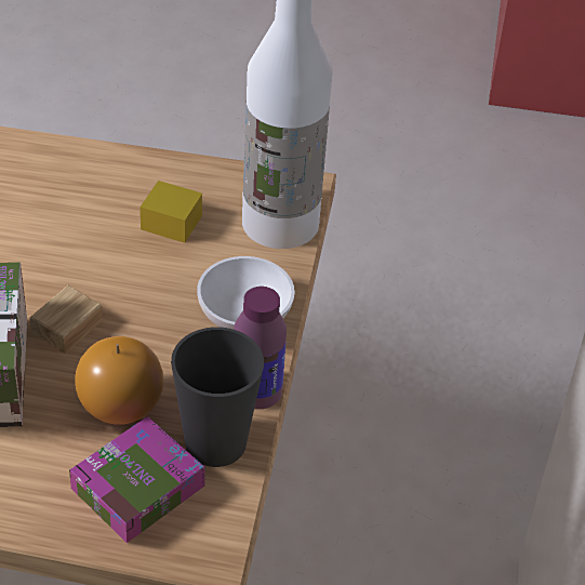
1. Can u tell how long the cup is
Somewhere around 114 millimeters.
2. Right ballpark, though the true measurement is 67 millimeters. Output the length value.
The answer is 67 millimeters.
